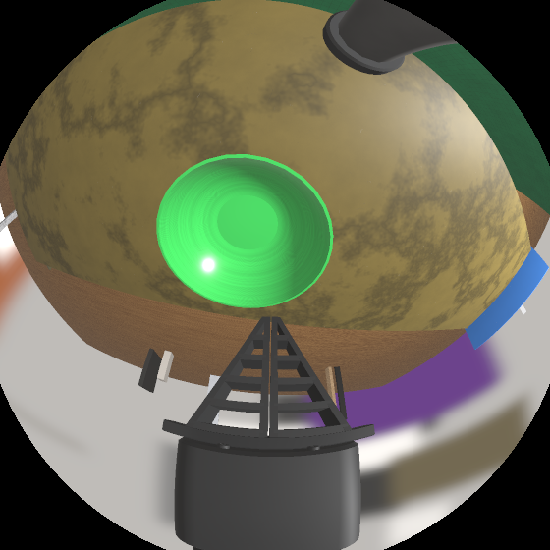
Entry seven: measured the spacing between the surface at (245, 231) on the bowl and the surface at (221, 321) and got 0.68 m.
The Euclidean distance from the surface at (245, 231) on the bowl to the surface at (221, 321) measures 0.68 m.
